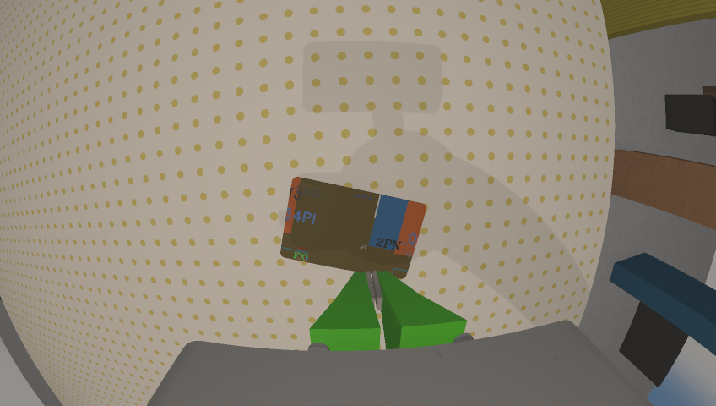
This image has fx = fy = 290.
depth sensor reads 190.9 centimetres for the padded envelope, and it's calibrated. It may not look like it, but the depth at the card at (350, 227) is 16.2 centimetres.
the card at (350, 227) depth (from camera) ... 16.2 centimetres.
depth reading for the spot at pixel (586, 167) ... 16.4 centimetres.
